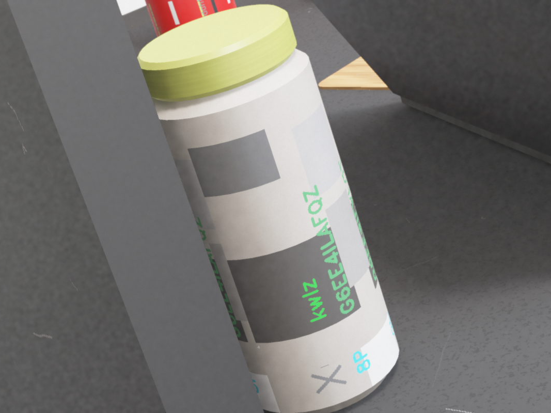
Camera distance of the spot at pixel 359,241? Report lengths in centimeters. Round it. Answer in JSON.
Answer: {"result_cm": 55}
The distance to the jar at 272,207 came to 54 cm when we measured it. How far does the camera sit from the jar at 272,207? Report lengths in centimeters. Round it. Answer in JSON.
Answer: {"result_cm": 54}
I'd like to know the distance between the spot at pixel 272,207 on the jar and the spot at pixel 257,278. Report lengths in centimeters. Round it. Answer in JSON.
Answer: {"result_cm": 3}
